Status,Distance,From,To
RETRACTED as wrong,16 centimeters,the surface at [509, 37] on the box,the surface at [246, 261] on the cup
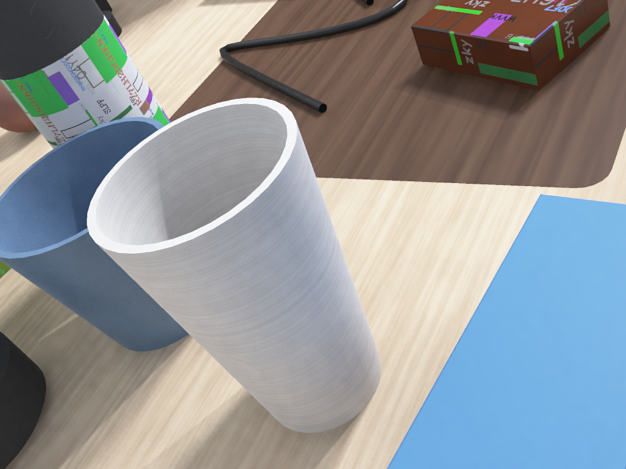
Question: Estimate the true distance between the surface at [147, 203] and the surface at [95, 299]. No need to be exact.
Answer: It's about 8 centimeters.

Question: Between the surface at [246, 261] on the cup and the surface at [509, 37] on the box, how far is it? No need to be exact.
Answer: I get 23 centimeters.

